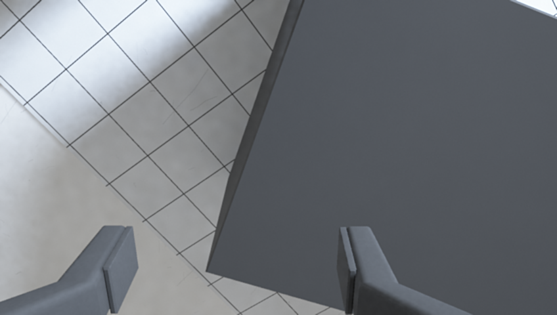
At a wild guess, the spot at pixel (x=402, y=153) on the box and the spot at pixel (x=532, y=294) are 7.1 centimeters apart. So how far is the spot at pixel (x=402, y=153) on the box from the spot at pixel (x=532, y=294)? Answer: about 10.3 centimeters
